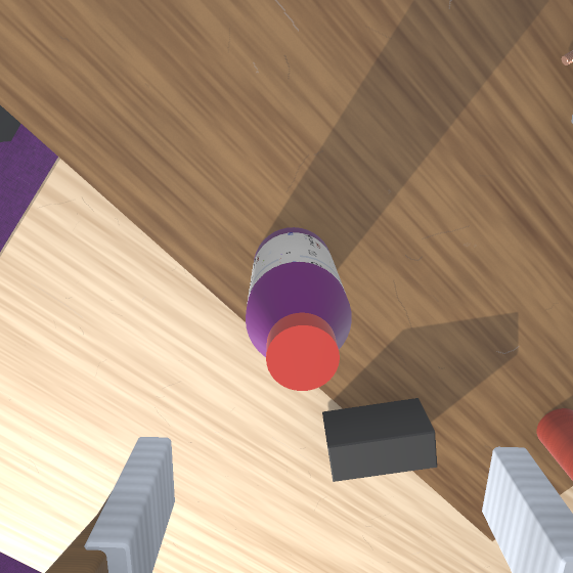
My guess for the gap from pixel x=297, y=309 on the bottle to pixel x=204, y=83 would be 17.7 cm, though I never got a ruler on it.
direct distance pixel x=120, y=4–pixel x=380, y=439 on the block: 30.2 cm
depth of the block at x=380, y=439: 31.9 cm
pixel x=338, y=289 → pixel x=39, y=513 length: 32.6 cm
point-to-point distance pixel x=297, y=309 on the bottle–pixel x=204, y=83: 15.6 cm
